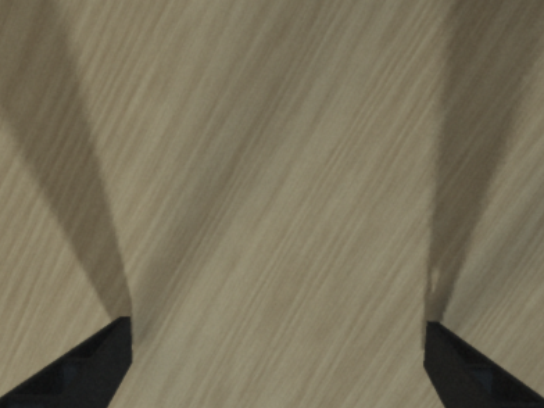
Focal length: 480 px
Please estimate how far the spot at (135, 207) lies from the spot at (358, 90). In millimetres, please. 74 millimeters
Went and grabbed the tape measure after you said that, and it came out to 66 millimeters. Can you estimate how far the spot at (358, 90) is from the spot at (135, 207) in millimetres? 66 millimeters
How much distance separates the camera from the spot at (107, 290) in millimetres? 133 millimeters
